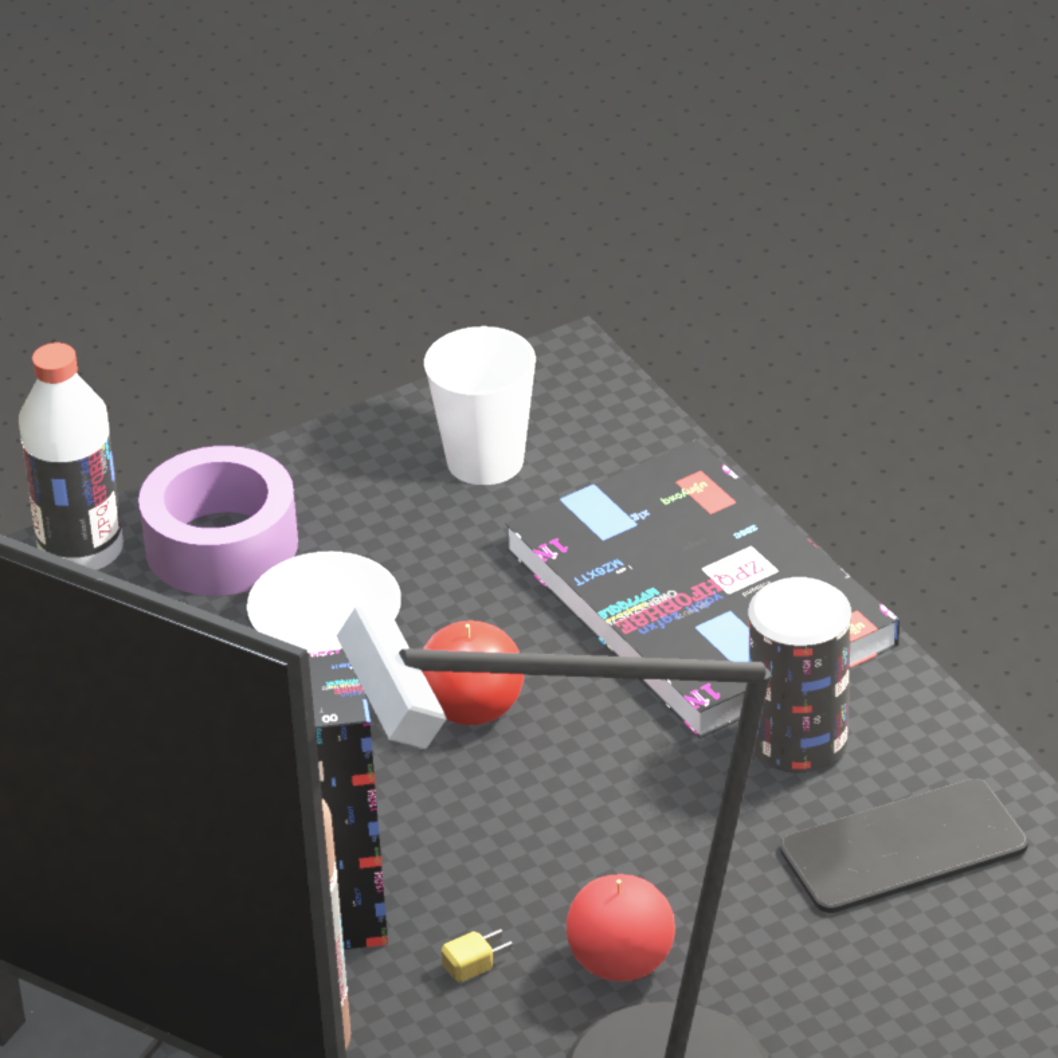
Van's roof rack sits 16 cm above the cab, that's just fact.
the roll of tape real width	11 cm
